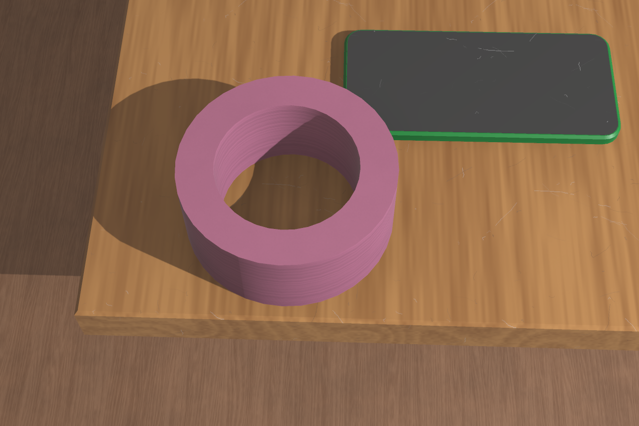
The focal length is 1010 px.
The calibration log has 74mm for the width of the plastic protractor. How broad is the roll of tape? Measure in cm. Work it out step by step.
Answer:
Distance ≈ 51.5 cm
Edges: (175, 177), (395, 203)
Apparent size = √((395 - 175)² + (203 - 177)²) = 222 px
Real size = distance × apparent size / focal length = 51.5 × 222 / 1010 = 11.3 cm
